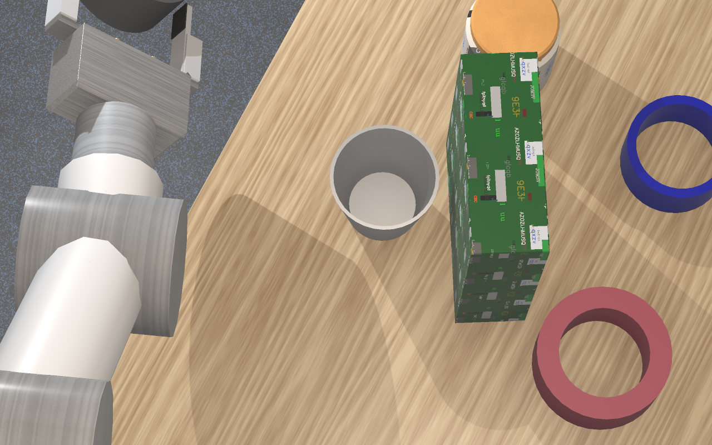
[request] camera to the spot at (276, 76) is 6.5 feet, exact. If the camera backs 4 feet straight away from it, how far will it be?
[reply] 10.5 feet
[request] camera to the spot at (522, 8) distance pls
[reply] 6.2 feet
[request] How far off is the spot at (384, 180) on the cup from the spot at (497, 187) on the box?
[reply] 0.8 feet
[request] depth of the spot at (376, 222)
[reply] 6.4 feet
